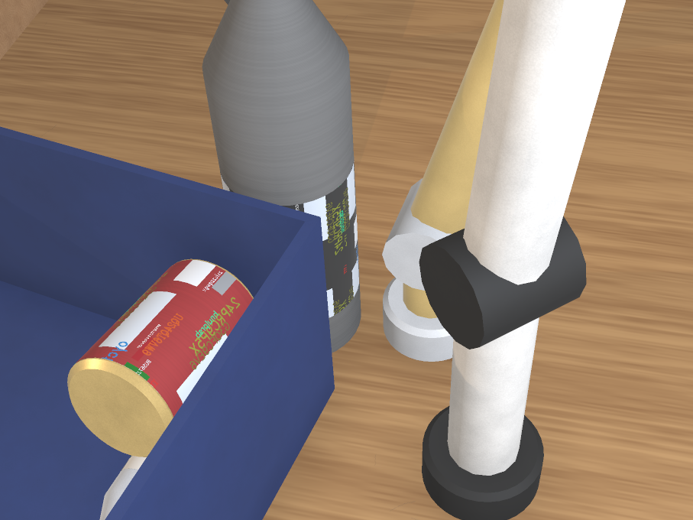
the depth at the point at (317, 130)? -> 580mm
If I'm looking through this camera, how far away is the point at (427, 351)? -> 707mm
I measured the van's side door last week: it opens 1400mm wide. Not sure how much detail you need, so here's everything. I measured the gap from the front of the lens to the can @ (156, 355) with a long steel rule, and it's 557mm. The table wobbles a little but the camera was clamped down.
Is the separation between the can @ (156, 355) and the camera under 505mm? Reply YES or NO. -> NO
